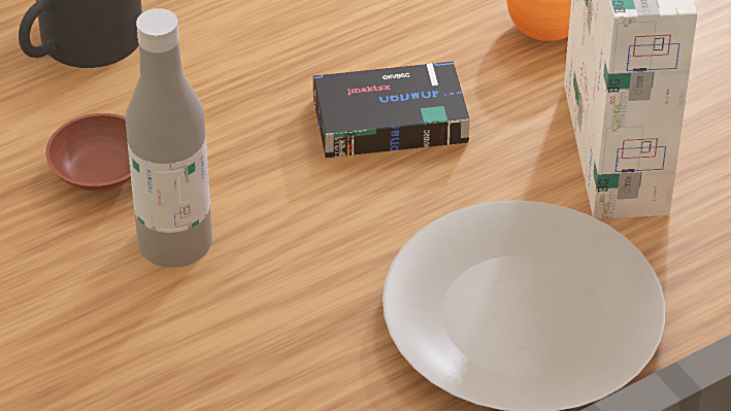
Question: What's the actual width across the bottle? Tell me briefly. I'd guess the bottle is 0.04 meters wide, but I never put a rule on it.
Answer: It measures about 0.06 meters.

